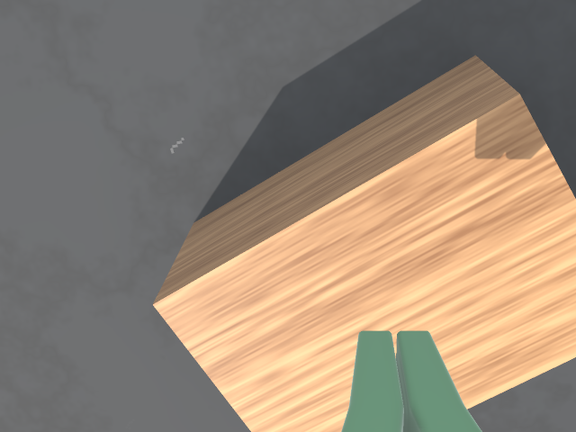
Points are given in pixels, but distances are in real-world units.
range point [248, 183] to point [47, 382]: 0.089 metres
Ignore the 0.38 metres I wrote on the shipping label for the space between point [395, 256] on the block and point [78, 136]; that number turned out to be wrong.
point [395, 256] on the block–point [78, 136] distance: 0.093 metres
